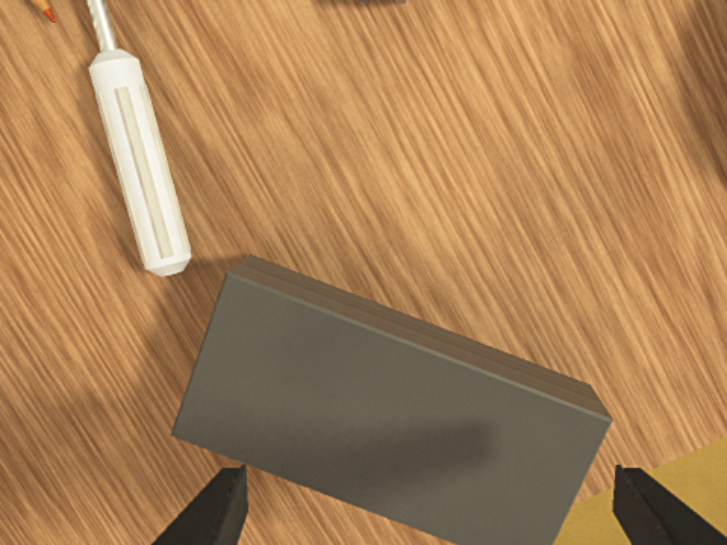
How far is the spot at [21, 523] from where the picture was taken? Estimated at 22.7 cm.
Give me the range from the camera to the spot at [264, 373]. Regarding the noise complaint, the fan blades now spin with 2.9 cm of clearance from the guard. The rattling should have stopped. About 18.2 cm from the camera.
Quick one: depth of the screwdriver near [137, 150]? 18.8 cm from the camera.
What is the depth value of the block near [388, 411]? Roughly 18.2 cm.
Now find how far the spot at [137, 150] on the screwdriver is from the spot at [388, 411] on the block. approx 9.3 cm
